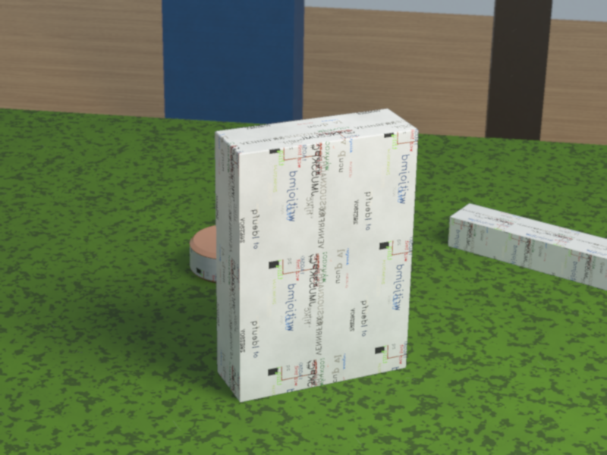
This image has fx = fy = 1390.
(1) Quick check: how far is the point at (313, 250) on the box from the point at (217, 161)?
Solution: 11.3 cm.
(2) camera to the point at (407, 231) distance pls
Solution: 124 cm.
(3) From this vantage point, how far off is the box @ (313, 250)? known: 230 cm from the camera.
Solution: 230 cm.
